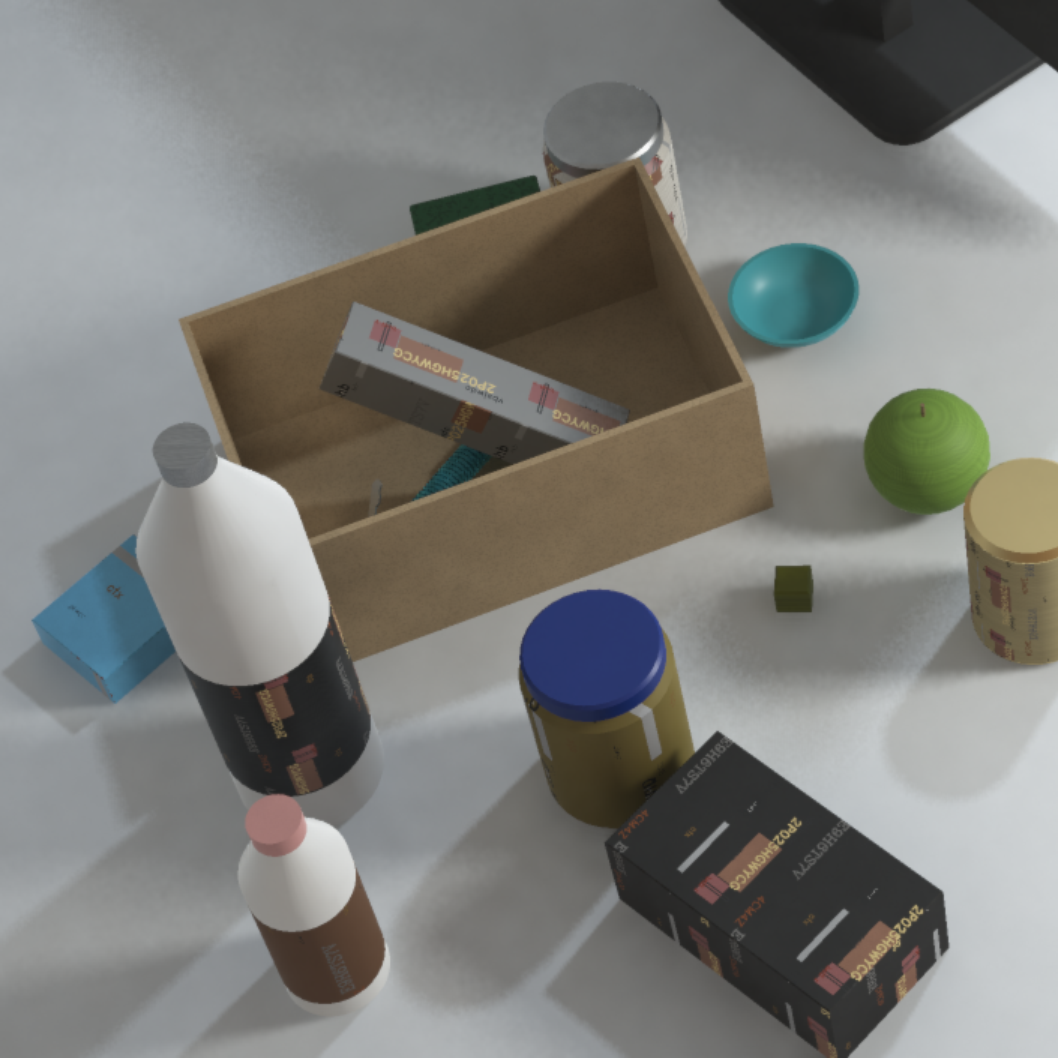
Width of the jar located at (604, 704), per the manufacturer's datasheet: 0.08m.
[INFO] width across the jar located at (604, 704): 0.08m.
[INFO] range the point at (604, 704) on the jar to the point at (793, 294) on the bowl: 0.39m.
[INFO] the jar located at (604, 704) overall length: 0.12m.
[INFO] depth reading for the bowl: 1.91m.
